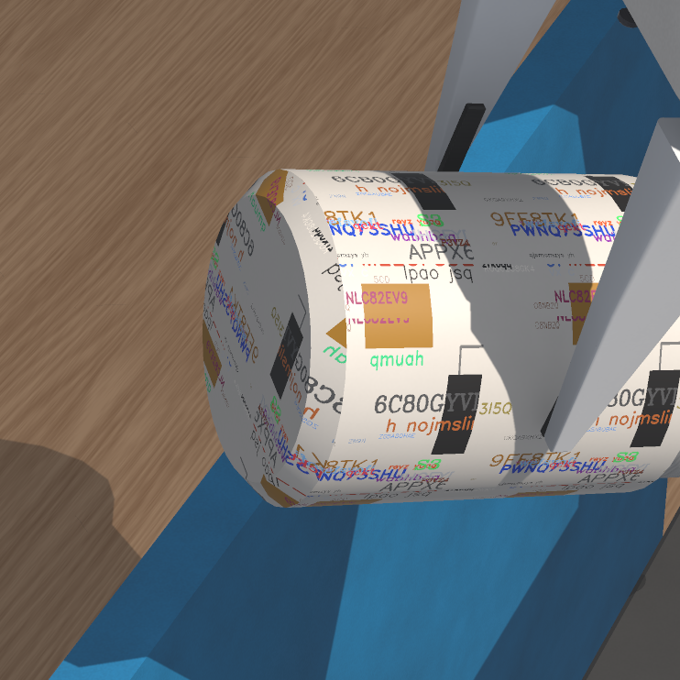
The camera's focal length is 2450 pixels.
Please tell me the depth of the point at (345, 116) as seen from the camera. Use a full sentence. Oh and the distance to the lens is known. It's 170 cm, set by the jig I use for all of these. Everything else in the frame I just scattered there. The point at (345, 116) sits 170 cm from the camera.
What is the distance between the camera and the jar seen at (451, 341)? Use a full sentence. The camera sees the jar seen at (451, 341) at a depth of 40.2 cm.
